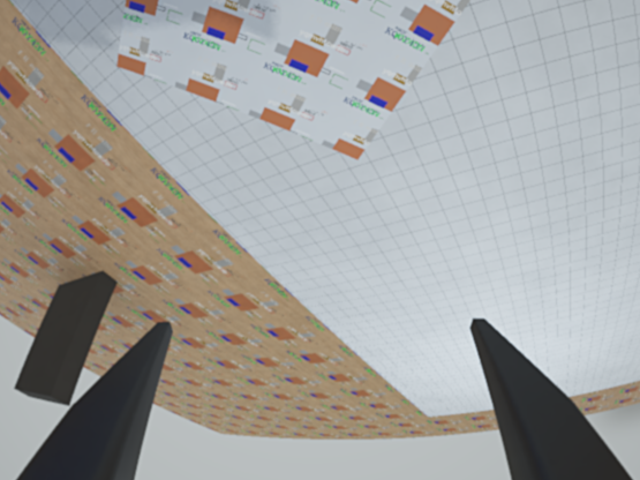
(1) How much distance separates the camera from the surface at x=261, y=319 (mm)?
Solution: 2203 mm
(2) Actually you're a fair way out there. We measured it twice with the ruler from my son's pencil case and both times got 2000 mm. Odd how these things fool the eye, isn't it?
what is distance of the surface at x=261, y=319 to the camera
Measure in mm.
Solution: 2000 mm
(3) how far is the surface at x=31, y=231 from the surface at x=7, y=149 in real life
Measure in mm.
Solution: 573 mm
